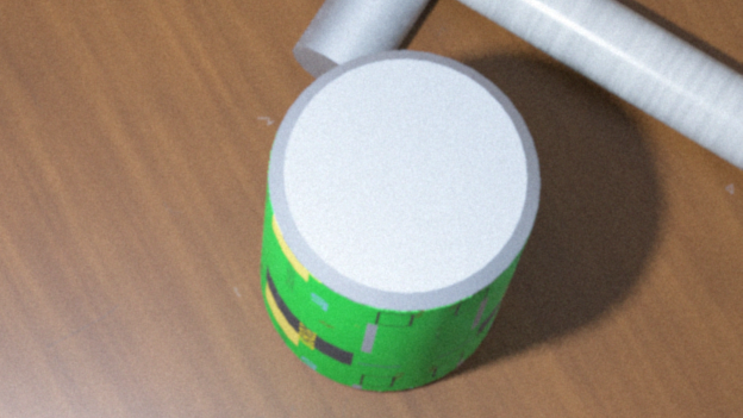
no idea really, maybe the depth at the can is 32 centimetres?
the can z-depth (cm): 79
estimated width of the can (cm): 7
